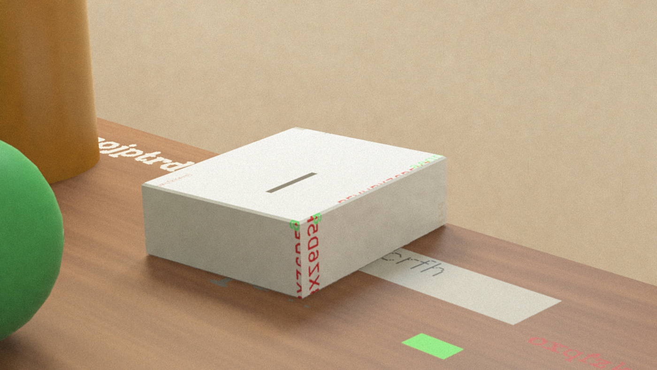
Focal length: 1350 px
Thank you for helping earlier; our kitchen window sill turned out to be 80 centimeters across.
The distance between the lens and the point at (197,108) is 101 centimeters.
